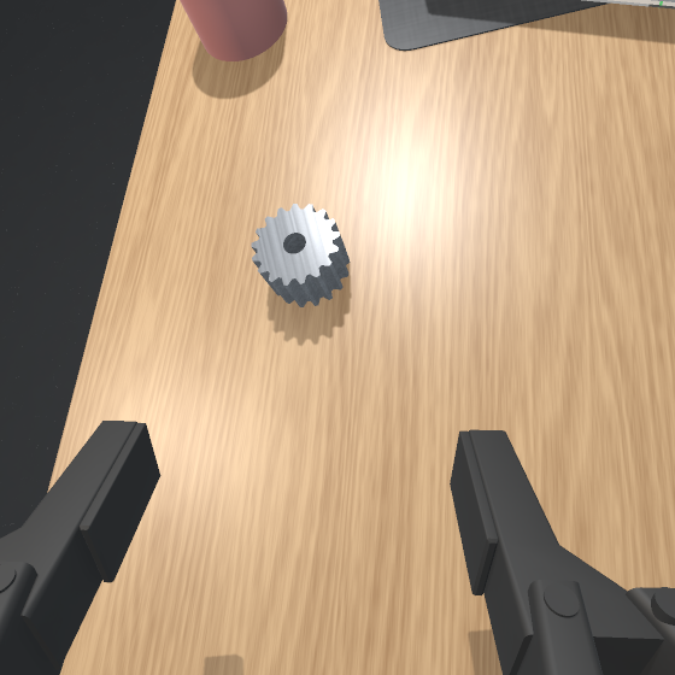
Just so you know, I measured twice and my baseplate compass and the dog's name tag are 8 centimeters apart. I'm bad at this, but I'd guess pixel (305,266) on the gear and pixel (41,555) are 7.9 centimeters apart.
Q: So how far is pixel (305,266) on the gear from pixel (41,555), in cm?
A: 10.9
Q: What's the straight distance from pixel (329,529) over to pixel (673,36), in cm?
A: 21.8
